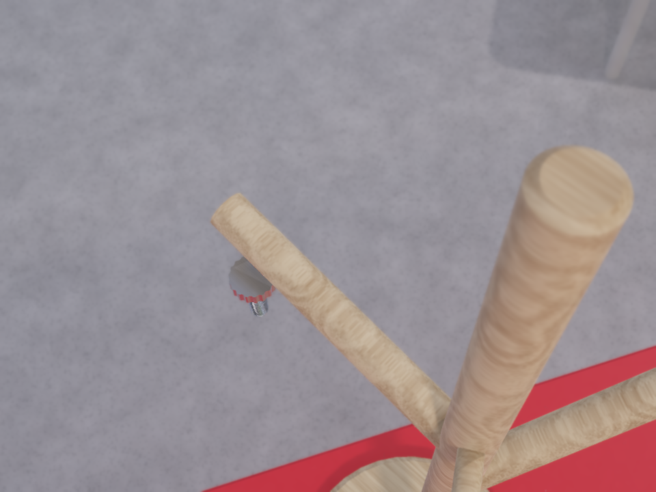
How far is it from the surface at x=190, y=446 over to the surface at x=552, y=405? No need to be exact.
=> ~89 cm.
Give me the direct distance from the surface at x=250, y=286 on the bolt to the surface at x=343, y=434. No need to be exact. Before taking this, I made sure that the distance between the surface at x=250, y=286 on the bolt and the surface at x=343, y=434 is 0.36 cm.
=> I think there's been a mix-up: it looks like 105 cm, not 0.36 cm.
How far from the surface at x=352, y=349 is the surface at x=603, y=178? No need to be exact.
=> ~12 cm.
